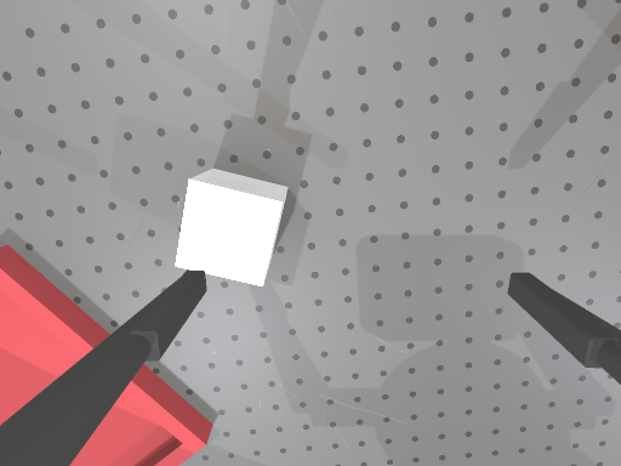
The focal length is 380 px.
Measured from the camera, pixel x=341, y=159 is 15.2 cm away.
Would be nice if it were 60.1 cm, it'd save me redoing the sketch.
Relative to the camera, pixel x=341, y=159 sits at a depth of 15.2 cm.
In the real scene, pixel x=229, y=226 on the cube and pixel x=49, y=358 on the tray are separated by 12.1 cm, point to point.
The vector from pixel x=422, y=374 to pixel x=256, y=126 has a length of 13.6 cm.
